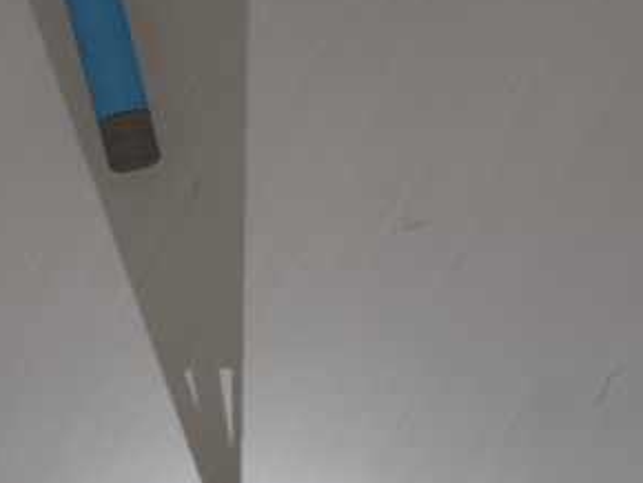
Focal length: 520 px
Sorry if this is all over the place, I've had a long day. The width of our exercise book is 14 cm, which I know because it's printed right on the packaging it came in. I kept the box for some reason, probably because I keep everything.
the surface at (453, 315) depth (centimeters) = 17
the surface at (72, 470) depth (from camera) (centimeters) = 14
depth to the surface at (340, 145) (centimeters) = 16
